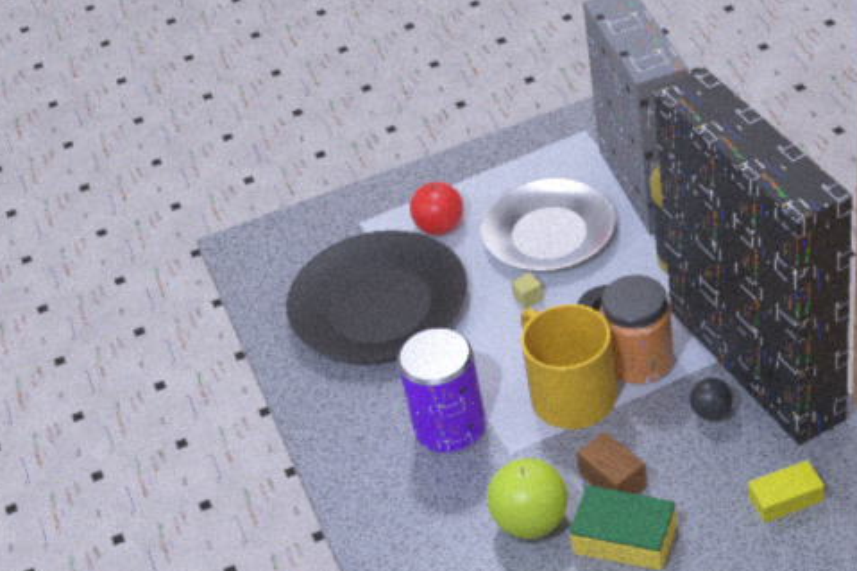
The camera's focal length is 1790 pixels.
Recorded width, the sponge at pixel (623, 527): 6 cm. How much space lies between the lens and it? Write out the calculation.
Physical size = 6.0 cm (your figure)
Edge pixels: (616, 561), (629, 493)
Size in the image = √((629 − 616)² + (561 − 493)²) = 69 px
Depth = focal length × physical size ÷ size in the image = 1790 × 6.0 ÷ 69 = 155.7 cm
